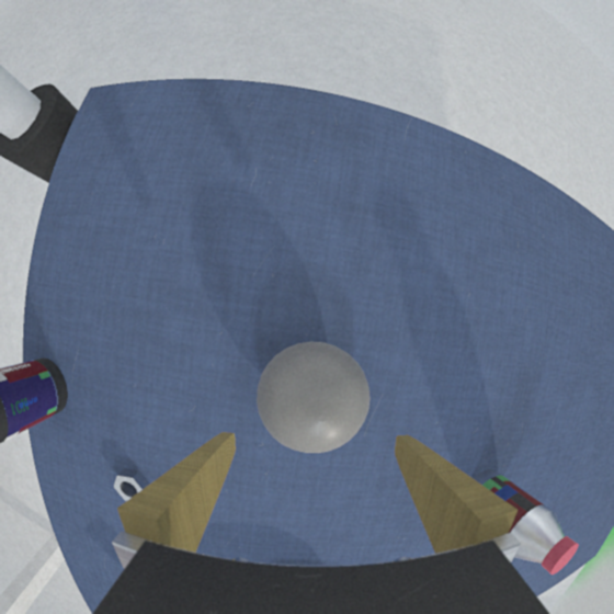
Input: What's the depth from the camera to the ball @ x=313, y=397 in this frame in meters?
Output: 0.137 metres
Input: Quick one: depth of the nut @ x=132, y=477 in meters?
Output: 0.175 metres
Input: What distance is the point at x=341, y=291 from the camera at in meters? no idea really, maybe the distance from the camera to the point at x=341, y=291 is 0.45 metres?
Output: 0.204 metres
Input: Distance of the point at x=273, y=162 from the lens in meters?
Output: 0.198 metres
